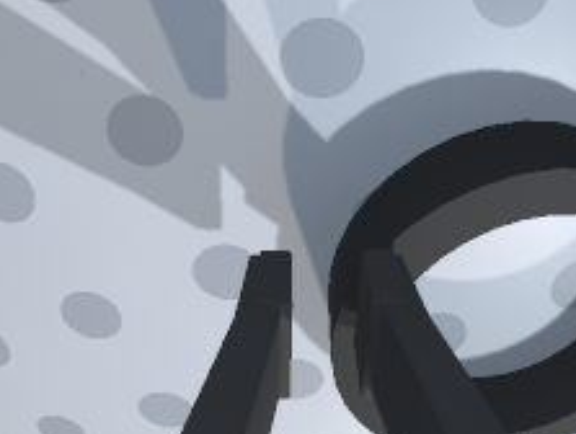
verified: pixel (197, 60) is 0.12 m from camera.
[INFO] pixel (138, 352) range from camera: 0.164 m
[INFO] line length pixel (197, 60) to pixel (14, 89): 0.041 m
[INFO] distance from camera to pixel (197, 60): 0.12 m
